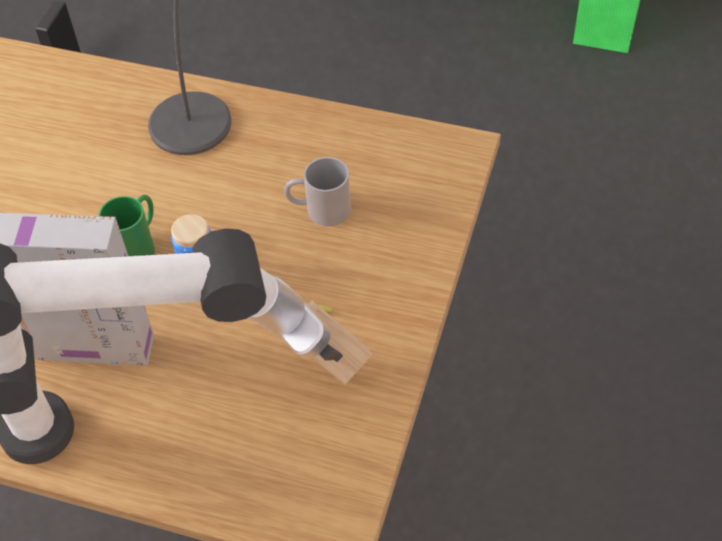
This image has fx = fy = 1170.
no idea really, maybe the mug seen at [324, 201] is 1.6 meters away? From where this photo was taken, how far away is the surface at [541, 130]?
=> 3.27 meters
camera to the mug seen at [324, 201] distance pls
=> 1.97 meters
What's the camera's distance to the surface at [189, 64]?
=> 3.47 meters
